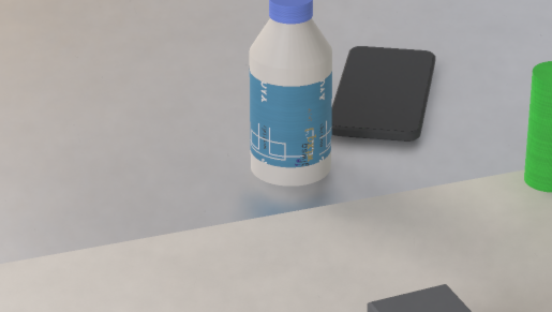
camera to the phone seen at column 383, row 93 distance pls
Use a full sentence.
Relative to the camera, the phone seen at column 383, row 93 sits at a depth of 1301 millimetres.
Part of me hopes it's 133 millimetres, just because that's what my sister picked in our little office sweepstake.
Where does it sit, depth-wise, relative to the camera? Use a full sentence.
Relative to the camera, the phone seen at column 383, row 93 sits at a depth of 1301 millimetres.
